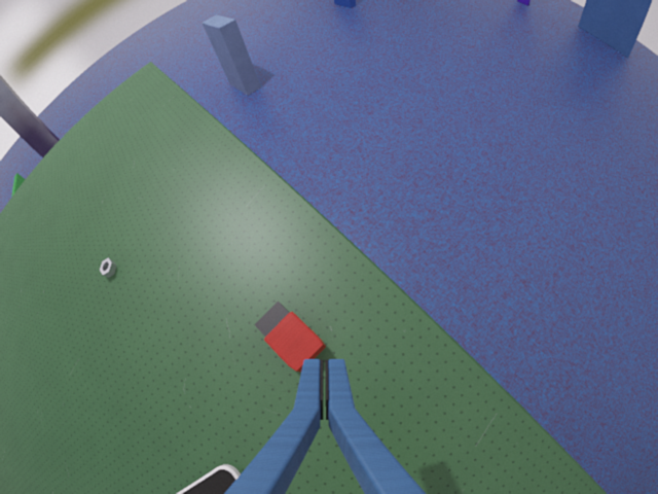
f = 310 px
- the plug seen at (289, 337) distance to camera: 19.1 centimetres
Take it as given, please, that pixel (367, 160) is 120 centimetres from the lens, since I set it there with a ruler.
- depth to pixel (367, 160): 120 centimetres
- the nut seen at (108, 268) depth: 25 centimetres
